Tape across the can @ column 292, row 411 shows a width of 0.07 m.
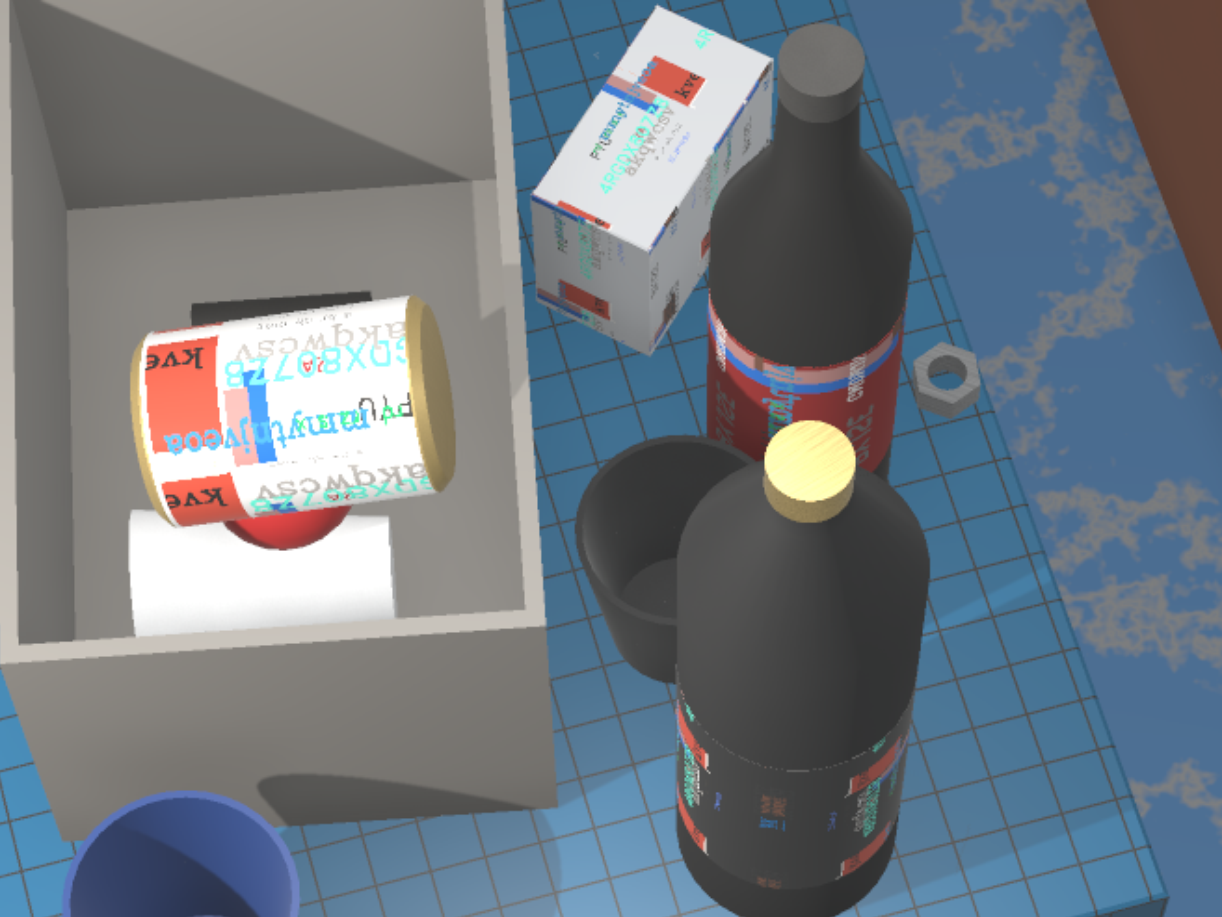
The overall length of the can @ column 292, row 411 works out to 0.12 m.
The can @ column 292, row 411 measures 0.07 m across.
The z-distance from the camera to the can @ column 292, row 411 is 1.45 m.
